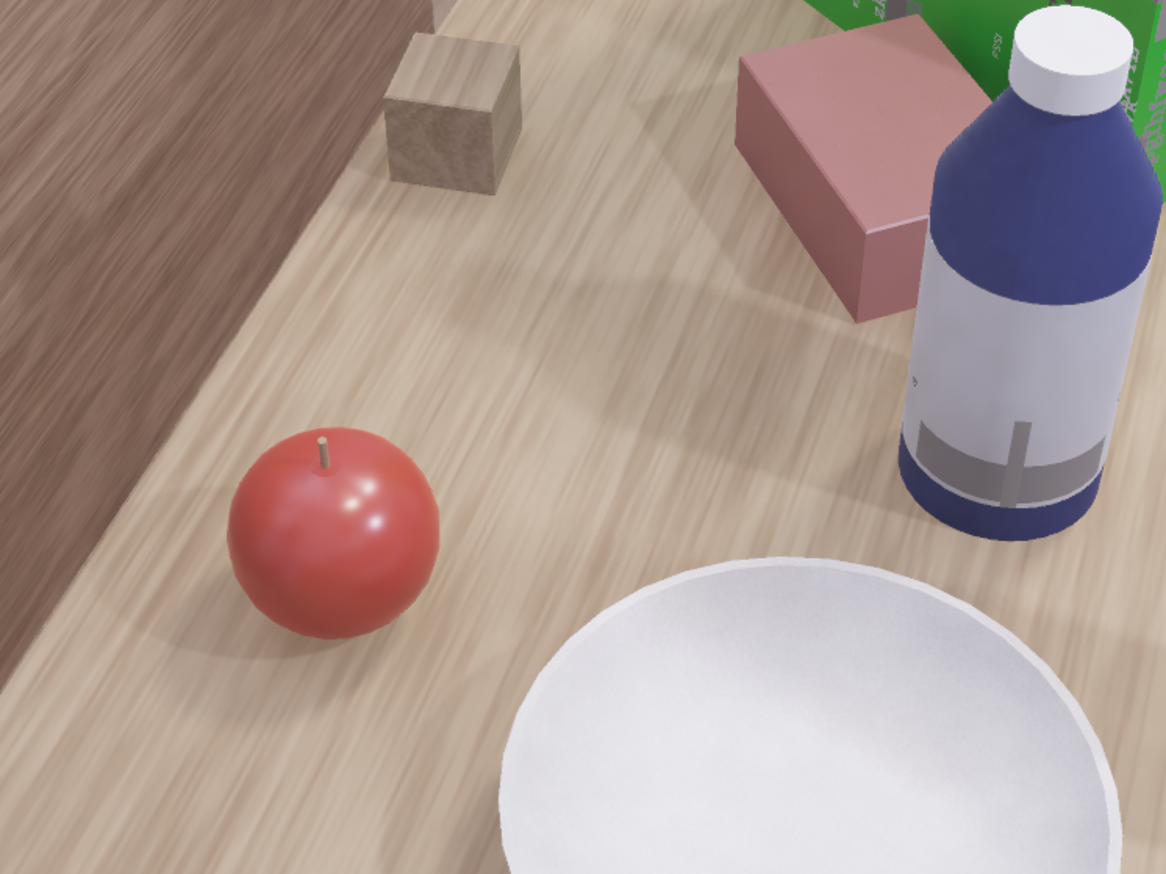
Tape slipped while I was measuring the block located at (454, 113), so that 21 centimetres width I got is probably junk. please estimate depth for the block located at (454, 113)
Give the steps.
Real span ≈ 5.1 cm
Endpoints: (384, 104), (520, 122)
Span in the image = sqrt((520 - 384)^2 + (122 - 104)^2) = 137 px
Focal length ≈ 2180 px
Distance = focal length * real span / span in the image = 2180 * 5.1 / 137 = 81.2 cm
